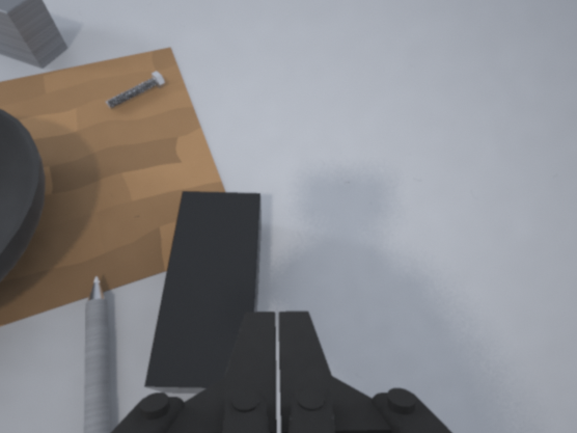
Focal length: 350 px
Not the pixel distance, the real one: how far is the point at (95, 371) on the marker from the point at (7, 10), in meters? 0.302 meters
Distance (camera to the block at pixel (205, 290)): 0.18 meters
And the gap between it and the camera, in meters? 0.18 meters
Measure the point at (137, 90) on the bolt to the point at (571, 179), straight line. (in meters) 0.359 meters
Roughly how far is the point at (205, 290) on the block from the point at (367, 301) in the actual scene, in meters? 0.102 meters
